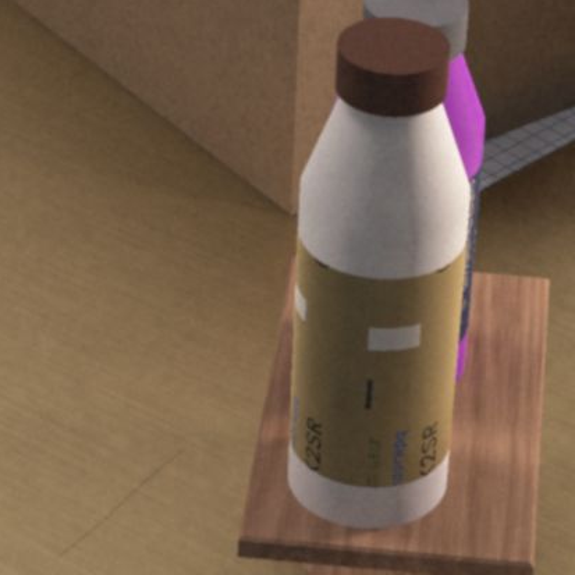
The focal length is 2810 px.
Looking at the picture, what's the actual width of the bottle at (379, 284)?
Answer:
Approximately 4.6 centimetres.
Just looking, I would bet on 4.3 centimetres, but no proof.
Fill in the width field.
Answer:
Approximately 4.6 centimetres.
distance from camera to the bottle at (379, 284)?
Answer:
Approximately 75.2 centimetres.
